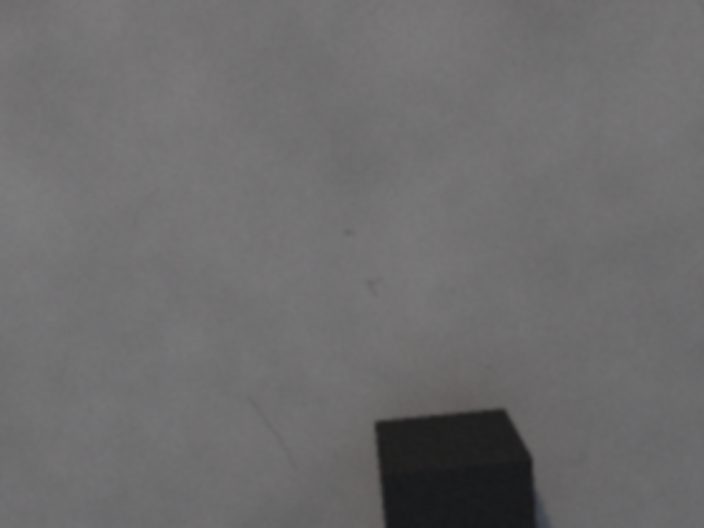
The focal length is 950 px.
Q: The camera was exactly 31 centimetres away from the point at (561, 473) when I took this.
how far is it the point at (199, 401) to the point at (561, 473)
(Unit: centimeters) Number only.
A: 12
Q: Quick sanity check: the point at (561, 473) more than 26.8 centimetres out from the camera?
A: yes
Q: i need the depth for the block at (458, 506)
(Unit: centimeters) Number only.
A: 26.6
